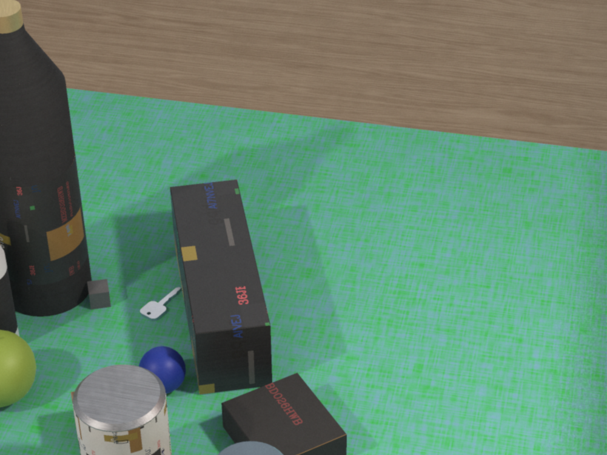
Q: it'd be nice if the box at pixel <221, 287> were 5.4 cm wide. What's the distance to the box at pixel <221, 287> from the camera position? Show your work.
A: Actual size ≈ 7.1 cm
Opposite edges: (182, 292), (259, 279)
Size in the image = √((259 - 182)² + (292 - 279)²) = 78 px
Focal length ≈ 1500 px
Distance from the camera = focal length × actual size / size in the image = 1500 × 7.1 / 78 = 136.5 cm
